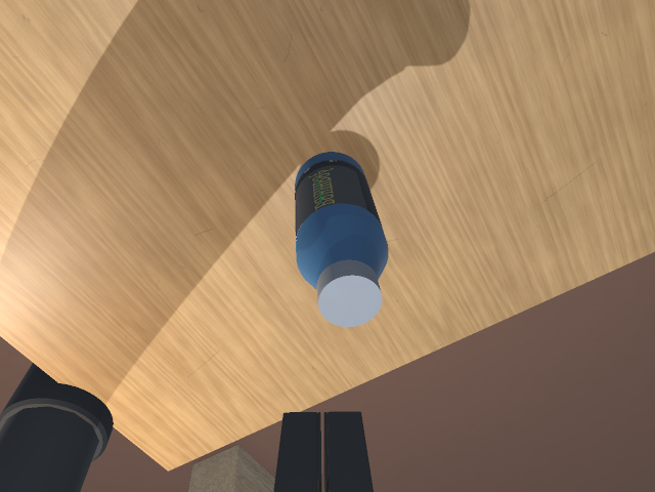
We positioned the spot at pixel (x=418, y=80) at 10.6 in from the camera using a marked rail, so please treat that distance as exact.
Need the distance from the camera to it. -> 10.6 in.
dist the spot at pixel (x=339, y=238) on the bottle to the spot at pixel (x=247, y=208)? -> 4.2 in.
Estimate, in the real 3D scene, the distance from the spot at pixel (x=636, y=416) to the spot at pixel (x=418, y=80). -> 64.8 in.
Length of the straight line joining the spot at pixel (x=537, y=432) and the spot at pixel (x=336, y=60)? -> 61.5 in.
